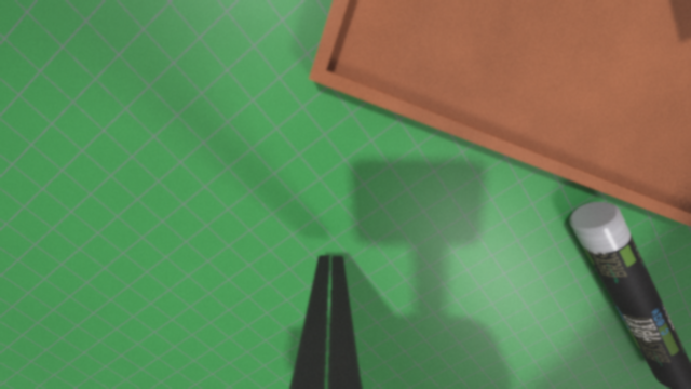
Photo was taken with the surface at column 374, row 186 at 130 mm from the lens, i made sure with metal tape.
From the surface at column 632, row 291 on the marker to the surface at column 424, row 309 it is 86 mm.
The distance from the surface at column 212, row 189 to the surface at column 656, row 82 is 169 mm.
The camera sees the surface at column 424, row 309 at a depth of 156 mm.
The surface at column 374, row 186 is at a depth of 130 mm.
